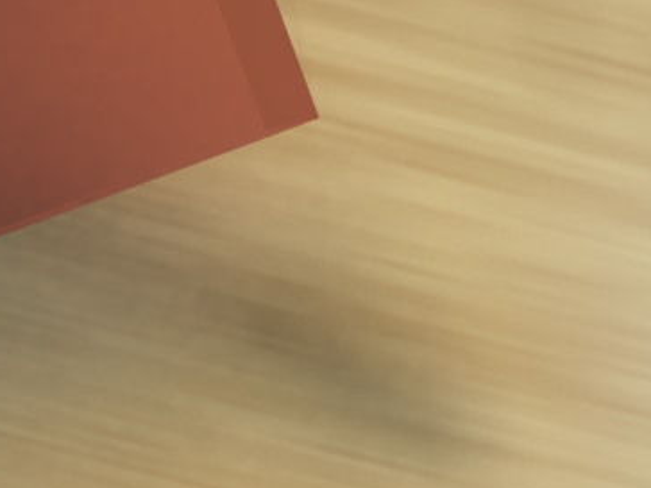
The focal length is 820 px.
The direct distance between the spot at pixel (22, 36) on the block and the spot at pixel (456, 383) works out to 74 millimeters.
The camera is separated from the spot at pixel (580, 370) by 117 millimeters.
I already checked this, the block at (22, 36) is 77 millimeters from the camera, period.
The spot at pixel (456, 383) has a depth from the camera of 119 millimeters.
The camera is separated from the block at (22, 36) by 77 millimeters.
